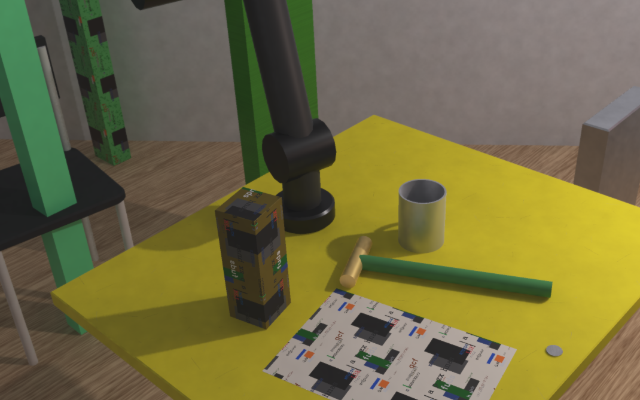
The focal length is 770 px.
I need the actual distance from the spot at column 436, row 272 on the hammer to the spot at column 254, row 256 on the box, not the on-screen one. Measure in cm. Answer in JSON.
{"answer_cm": 31}
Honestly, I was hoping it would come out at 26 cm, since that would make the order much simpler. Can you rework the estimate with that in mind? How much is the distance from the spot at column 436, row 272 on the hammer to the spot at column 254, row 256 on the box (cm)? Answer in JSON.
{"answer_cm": 31}
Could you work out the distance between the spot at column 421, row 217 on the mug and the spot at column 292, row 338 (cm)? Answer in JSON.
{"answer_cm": 29.9}
